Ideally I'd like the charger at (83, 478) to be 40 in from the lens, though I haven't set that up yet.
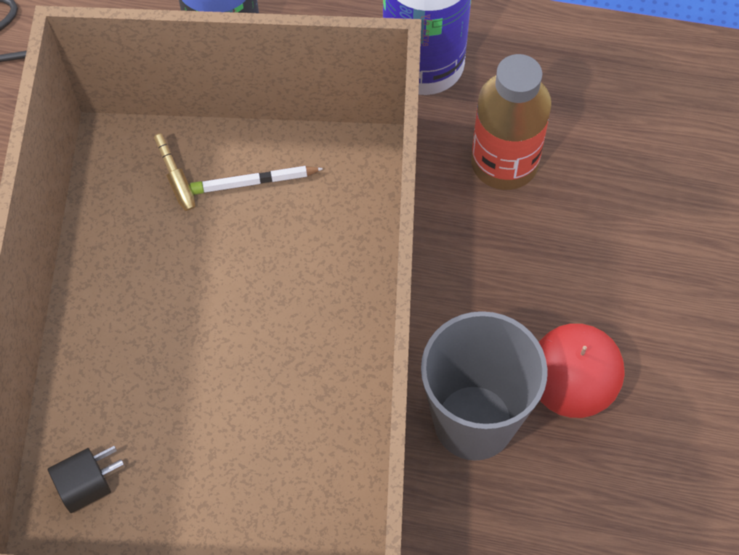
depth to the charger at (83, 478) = 33 in.
